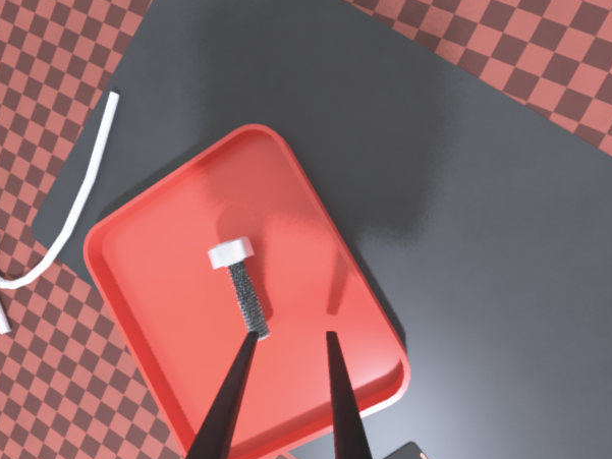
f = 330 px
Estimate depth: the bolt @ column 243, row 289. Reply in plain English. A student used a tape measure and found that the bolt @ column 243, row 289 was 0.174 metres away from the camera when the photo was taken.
0.174 metres, as you mentioned.
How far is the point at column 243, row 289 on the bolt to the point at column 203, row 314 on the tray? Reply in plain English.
Straight line: 0.041 metres.
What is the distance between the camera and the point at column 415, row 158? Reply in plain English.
It's 0.17 metres away.
